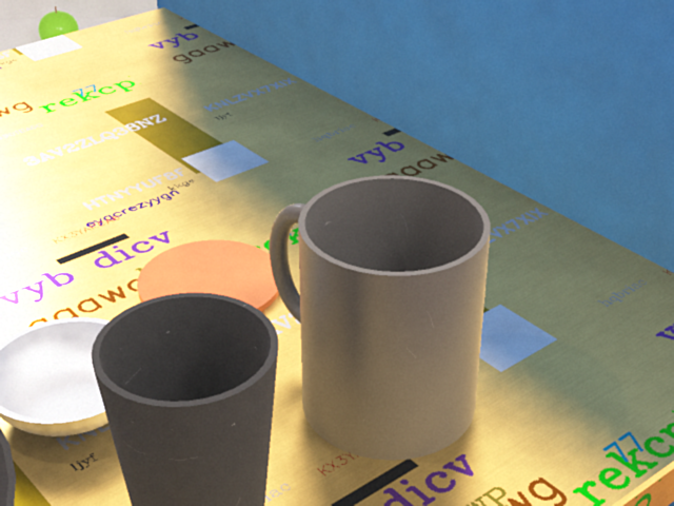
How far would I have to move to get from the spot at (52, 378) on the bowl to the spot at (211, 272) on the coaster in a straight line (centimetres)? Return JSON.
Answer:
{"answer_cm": 12.4}
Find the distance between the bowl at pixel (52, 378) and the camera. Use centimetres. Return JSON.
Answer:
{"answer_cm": 59.6}
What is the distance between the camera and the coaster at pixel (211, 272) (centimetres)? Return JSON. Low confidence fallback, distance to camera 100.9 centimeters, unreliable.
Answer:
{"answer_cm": 67.9}
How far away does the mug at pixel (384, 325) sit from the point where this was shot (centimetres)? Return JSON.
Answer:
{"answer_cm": 50.7}
